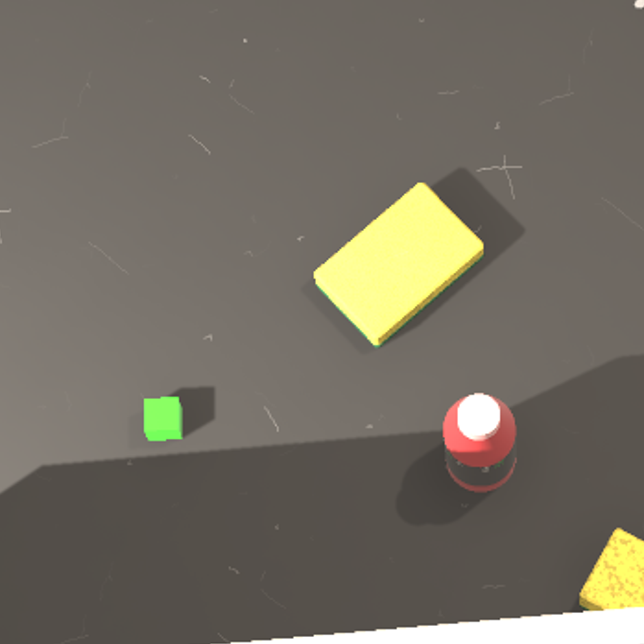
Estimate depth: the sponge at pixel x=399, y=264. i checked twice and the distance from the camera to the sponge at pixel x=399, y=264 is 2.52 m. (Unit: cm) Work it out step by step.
Distance ≈ 252.0 cm (given)
There's nothing to calculate: the depth is 252.0 cm.
